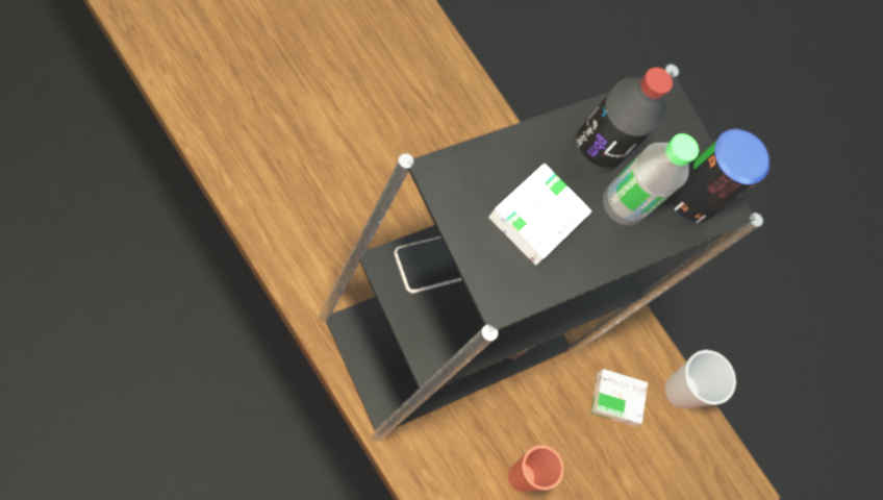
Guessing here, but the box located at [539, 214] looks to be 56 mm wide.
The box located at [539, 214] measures 90 mm across.
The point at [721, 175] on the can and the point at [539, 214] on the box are 201 mm apart.
